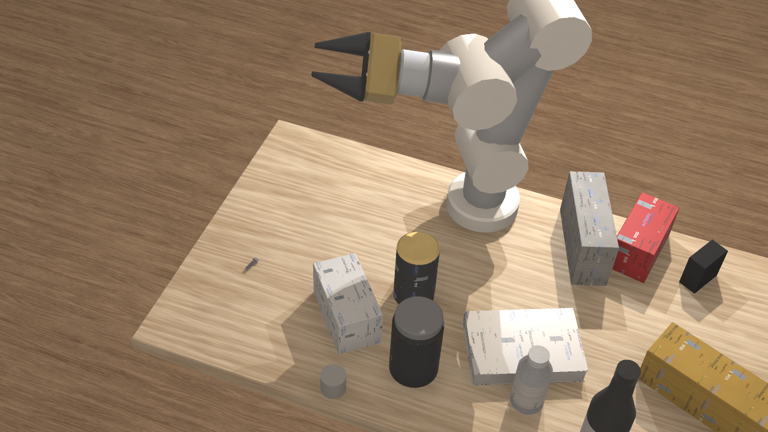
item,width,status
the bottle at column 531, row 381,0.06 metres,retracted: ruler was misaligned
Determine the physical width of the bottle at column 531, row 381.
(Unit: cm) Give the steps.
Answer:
Depth ≈ 137.5 cm
Endpoints: (515, 375), (549, 384)
Size in pixels = sqrt((549 - 515)^2 + (384 - 375)^2) = 35 px
Focal length ≈ 970 px
Physical size = depth * size in pixels / focal length = 137.5 * 35 / 970 = 5.0 cm
